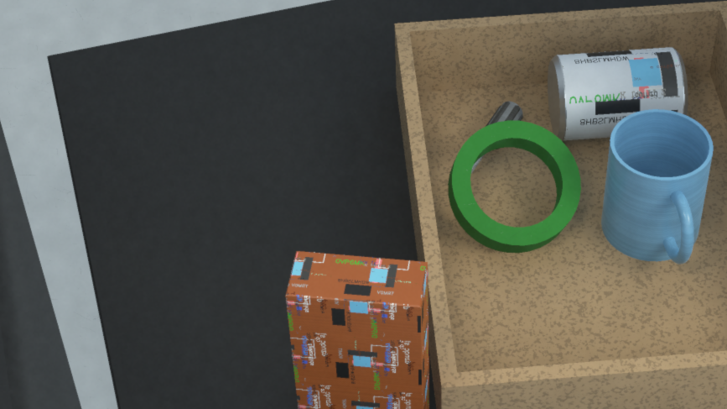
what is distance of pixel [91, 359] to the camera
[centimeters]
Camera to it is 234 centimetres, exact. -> 234 centimetres
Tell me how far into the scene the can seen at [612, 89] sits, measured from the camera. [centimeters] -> About 127 centimetres
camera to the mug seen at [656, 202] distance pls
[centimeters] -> About 117 centimetres
